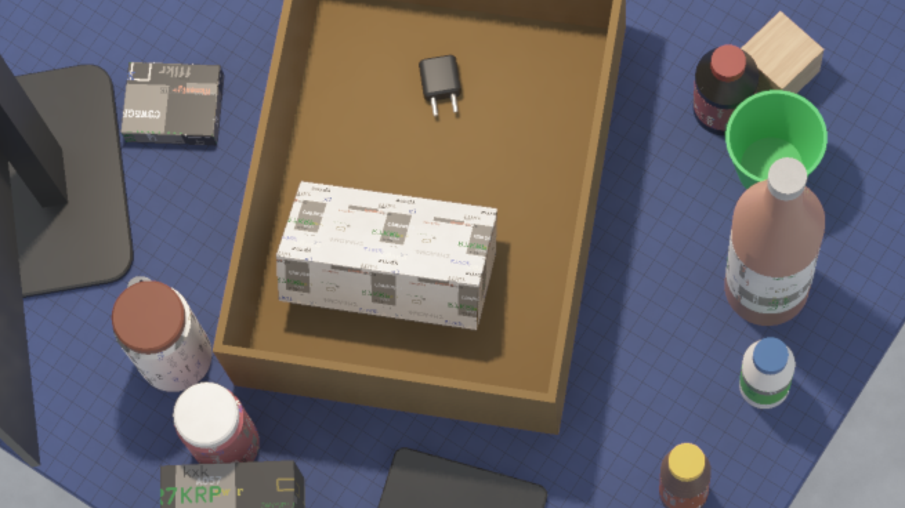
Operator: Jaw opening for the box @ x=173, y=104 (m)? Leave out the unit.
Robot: 0.09
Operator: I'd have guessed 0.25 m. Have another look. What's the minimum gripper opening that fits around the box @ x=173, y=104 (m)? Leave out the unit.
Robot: 0.09
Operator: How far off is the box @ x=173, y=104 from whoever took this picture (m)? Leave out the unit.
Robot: 2.28
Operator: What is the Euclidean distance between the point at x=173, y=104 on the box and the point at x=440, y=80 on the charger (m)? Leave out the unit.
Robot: 0.25
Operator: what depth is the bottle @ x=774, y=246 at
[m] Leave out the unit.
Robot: 2
